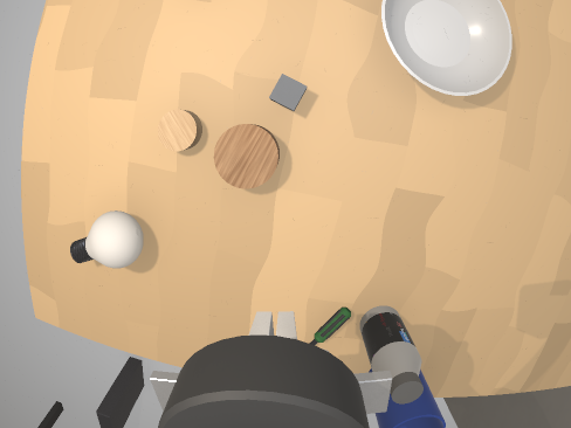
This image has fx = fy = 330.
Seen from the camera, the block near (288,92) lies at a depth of 277 mm.
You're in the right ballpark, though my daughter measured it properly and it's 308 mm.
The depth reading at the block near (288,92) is 308 mm.
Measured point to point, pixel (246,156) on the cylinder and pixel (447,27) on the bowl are 269 mm apart.
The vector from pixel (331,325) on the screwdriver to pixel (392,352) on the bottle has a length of 95 mm.
